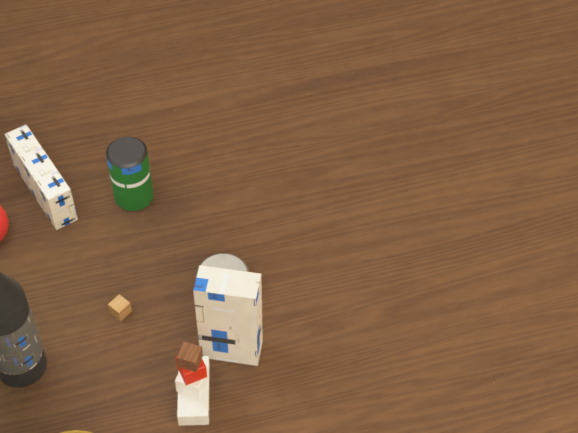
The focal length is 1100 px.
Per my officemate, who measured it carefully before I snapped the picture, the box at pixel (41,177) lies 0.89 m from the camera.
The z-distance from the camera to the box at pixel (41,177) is 0.89 m.
